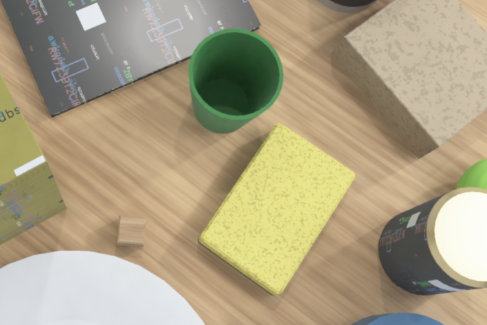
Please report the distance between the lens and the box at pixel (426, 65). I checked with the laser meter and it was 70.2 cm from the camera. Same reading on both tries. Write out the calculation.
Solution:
Distance from the camera = 70.2 cm, as given
No estimate is needed, so the answer is 70.2 cm.
